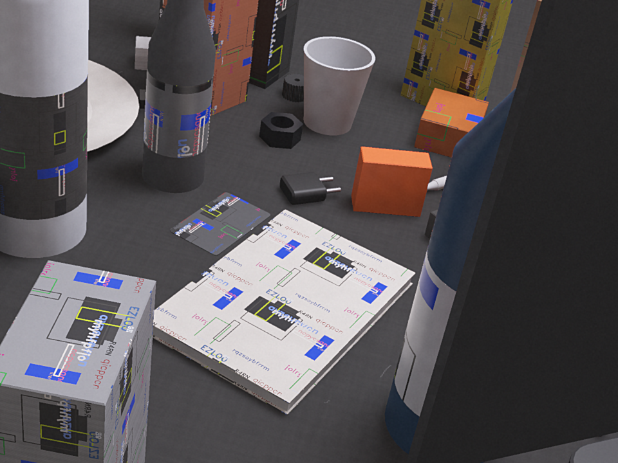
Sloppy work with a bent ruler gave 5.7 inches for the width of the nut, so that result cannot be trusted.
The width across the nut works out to 1.7 inches.
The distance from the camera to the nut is 40.7 inches.
